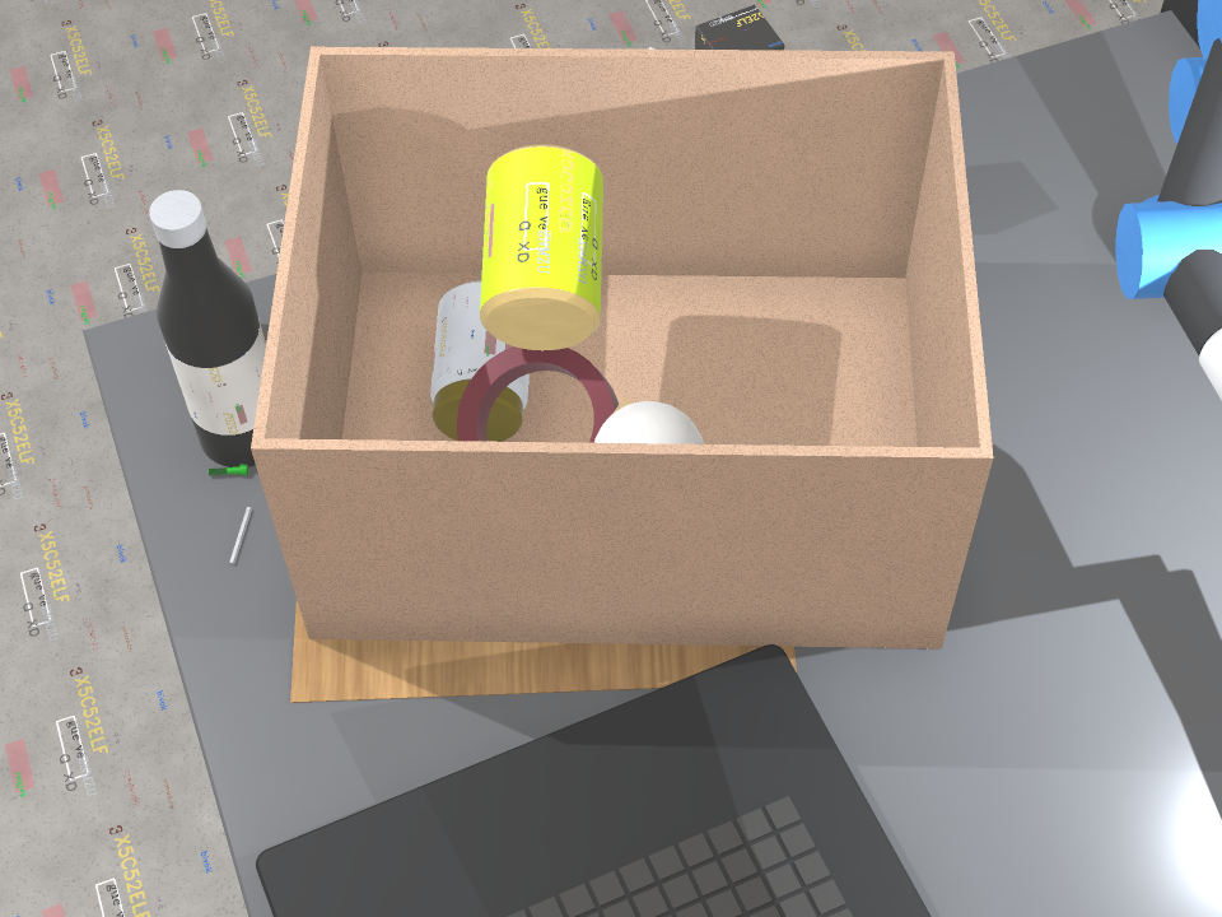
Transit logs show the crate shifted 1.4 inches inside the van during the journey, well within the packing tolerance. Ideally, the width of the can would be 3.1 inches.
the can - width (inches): 2.8
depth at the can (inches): 46.8
